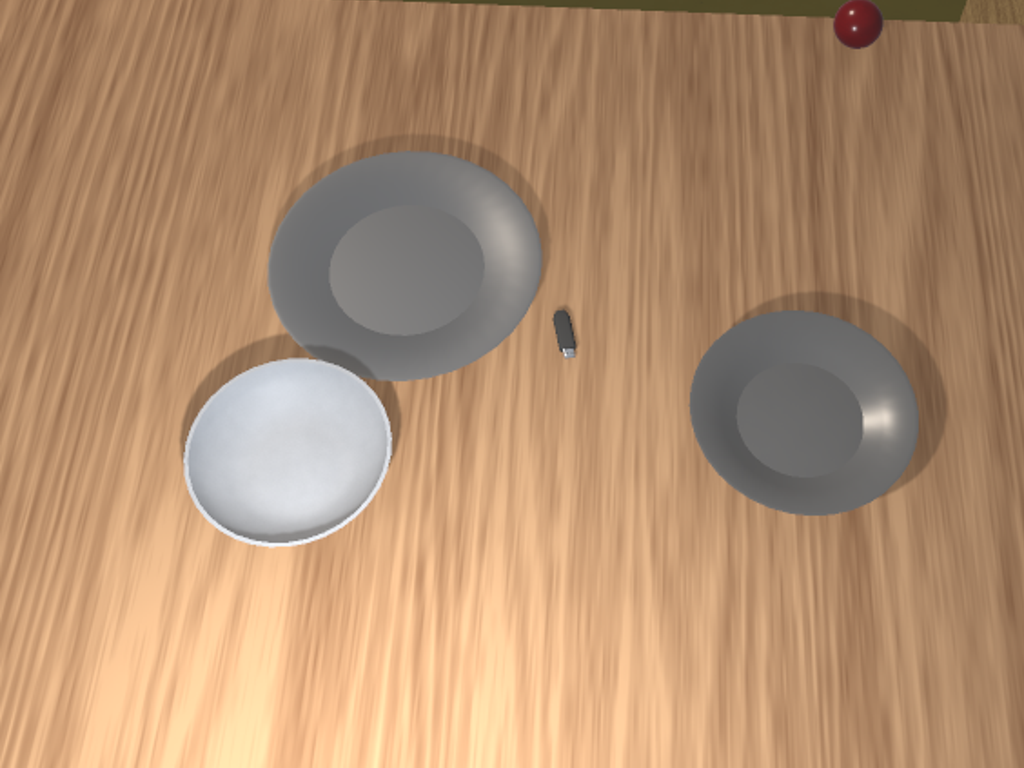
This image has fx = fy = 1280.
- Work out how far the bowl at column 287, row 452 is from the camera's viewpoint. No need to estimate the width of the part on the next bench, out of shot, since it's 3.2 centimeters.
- Approx. 92.7 centimeters
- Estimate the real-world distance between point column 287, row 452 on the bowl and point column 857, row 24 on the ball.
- Approx. 59.7 centimeters
